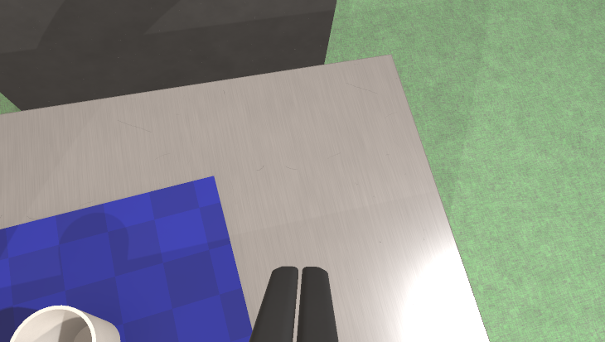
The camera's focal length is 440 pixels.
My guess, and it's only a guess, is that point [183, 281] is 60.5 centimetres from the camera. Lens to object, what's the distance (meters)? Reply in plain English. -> Estimated at 0.463 metres.
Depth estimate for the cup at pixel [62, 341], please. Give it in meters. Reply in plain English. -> I'd estimate 0.416 metres.
